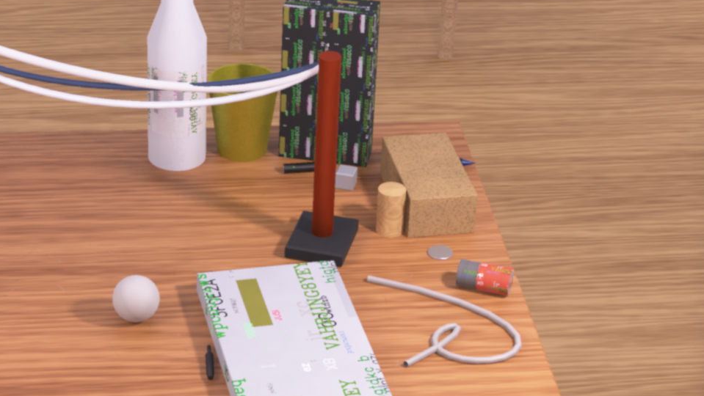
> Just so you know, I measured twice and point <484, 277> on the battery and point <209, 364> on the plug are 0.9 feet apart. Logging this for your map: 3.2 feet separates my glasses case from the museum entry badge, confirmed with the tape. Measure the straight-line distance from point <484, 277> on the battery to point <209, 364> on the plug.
0.9 feet
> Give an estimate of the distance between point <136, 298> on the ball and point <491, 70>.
approx. 6 feet
